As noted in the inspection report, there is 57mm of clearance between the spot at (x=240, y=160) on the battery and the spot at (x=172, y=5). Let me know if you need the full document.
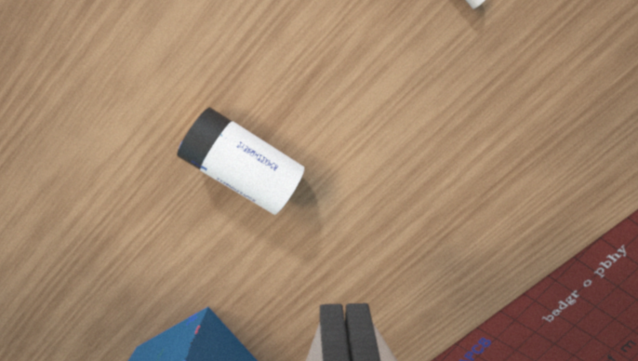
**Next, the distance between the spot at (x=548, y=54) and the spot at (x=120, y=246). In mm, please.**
180mm

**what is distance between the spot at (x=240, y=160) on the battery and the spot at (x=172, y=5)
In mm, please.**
Based on your figure, 57mm.

